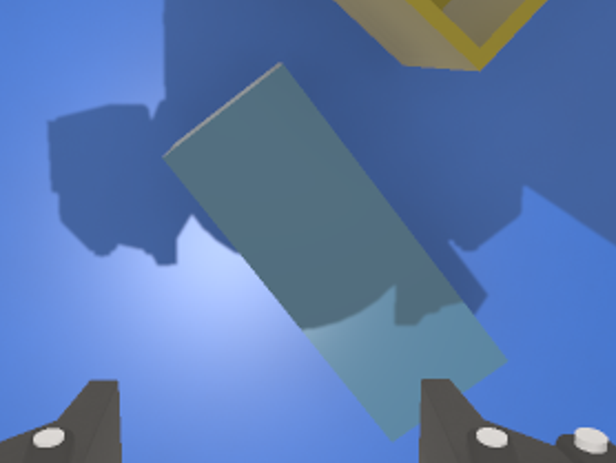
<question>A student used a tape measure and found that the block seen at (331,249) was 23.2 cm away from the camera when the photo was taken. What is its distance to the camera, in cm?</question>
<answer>I'll go with the given 23.2 cm.</answer>
